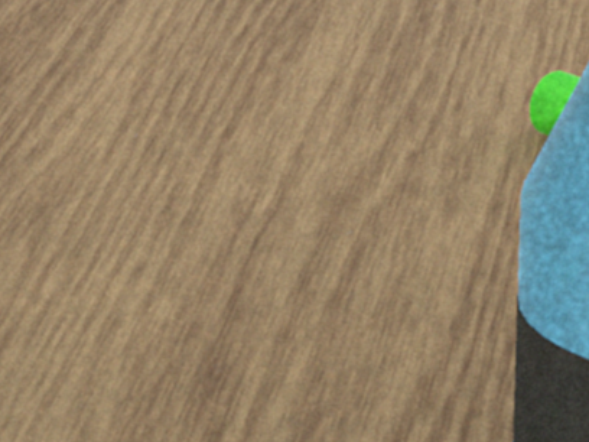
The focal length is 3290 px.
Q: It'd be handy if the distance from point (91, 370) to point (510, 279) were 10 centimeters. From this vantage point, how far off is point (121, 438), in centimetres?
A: 56.8 cm
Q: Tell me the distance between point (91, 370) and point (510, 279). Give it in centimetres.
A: 9.1 cm
